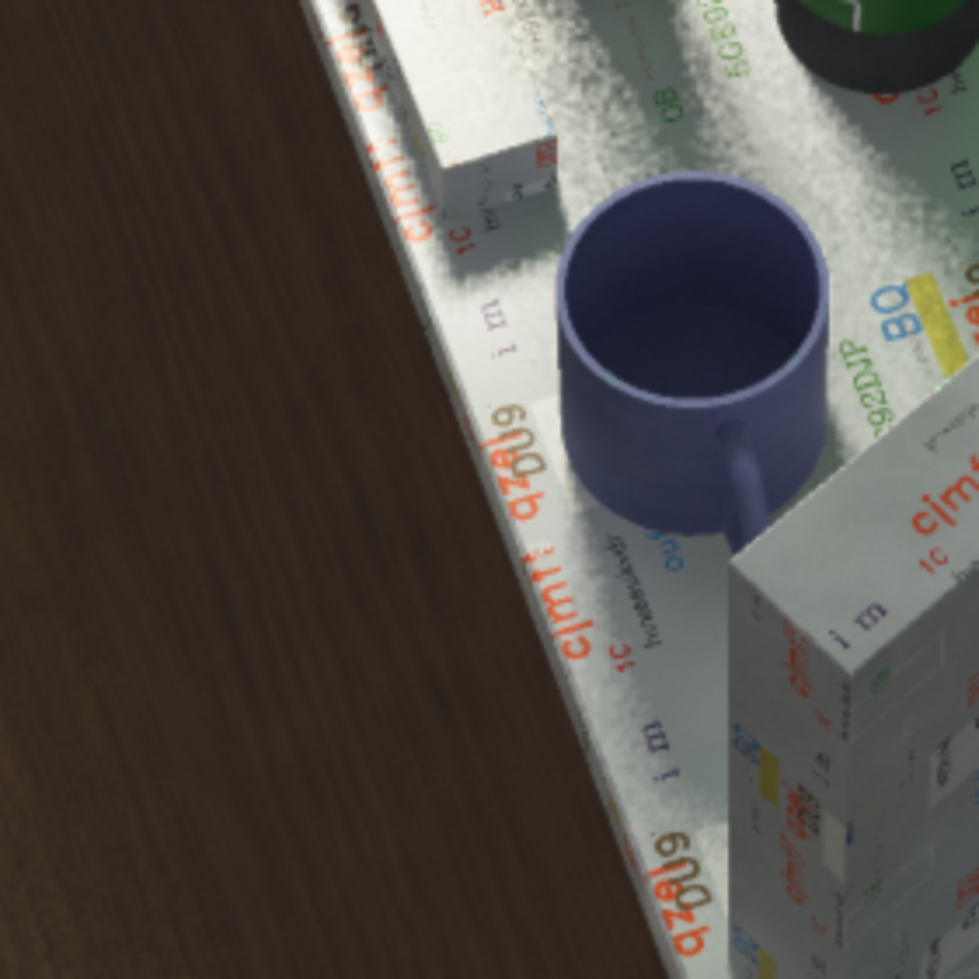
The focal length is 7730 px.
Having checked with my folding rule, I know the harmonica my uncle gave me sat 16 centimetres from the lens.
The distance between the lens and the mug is 266 centimetres.
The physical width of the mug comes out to 9 centimetres.
